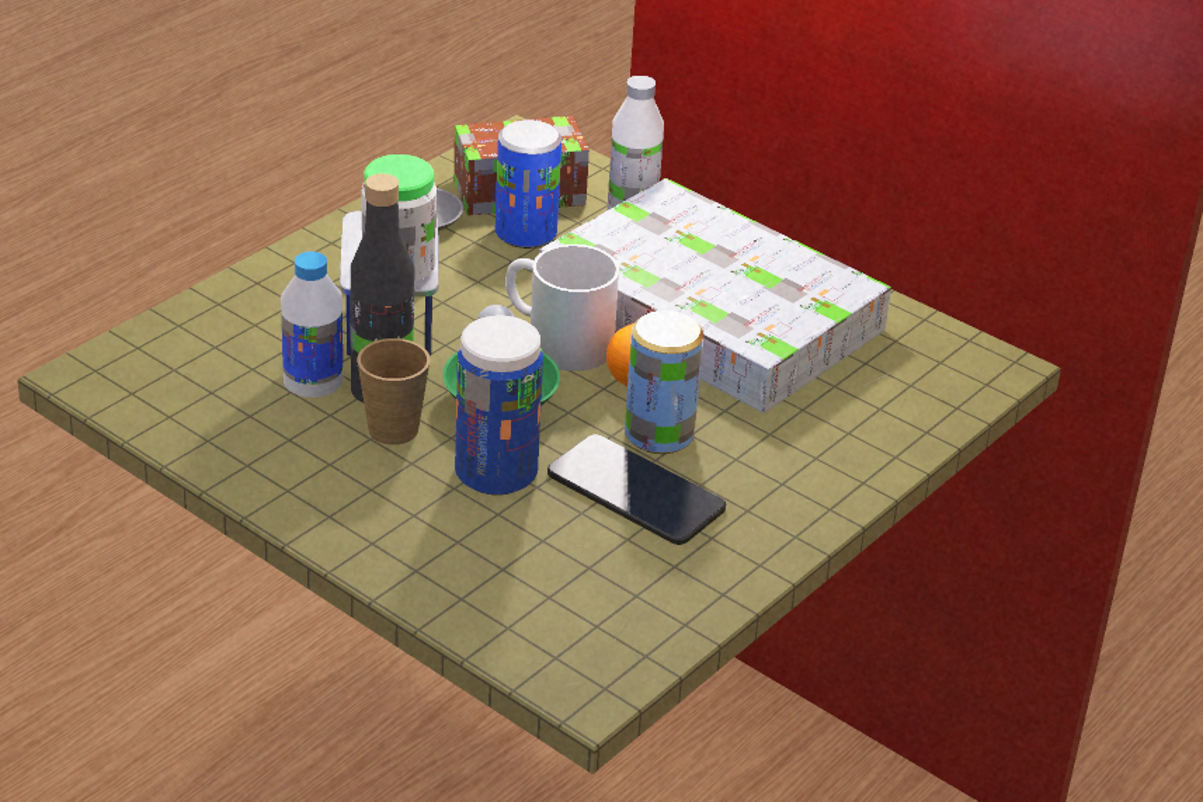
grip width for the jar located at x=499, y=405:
7 centimetres.
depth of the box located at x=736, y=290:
230 centimetres.
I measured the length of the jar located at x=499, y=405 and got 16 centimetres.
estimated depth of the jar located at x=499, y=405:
201 centimetres.
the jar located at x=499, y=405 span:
16 centimetres.
